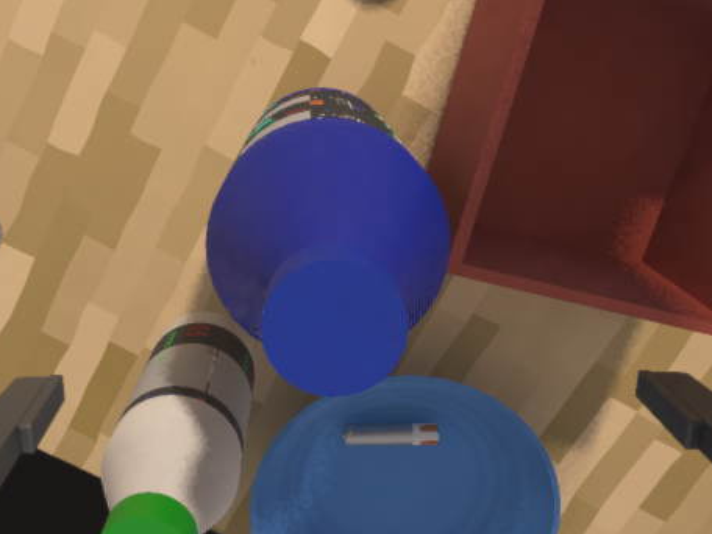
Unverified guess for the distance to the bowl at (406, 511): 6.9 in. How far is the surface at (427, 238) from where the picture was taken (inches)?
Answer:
Looks like 8 in.
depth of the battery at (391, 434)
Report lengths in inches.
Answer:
Roughly 14.8 in.
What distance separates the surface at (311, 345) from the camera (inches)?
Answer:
It's 6.3 in away.
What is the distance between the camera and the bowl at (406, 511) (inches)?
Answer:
The bowl at (406, 511) sits about 15.9 in away.
